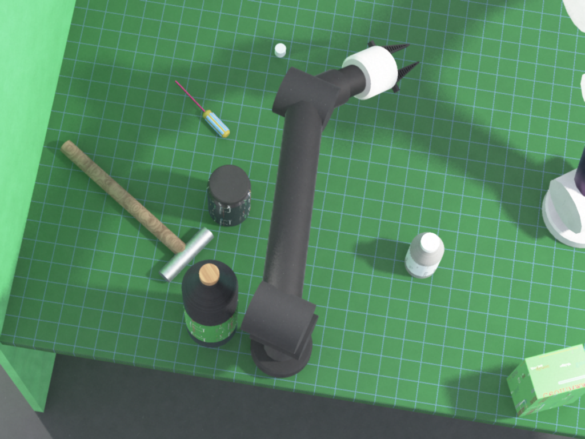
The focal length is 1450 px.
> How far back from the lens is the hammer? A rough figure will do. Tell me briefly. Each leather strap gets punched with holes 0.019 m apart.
Somewhere near 2.5 m.
